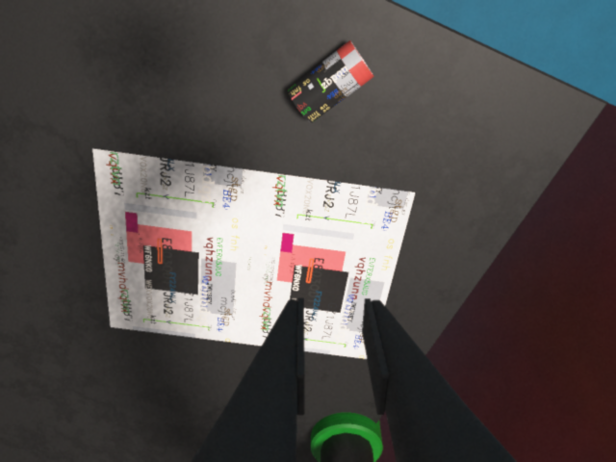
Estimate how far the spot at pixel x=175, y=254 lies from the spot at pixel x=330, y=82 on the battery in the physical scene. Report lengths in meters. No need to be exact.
About 0.24 m
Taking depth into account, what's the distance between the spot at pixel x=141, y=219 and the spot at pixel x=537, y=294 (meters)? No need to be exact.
About 0.68 m
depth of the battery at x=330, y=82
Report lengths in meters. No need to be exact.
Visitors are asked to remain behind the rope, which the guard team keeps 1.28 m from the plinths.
About 0.34 m
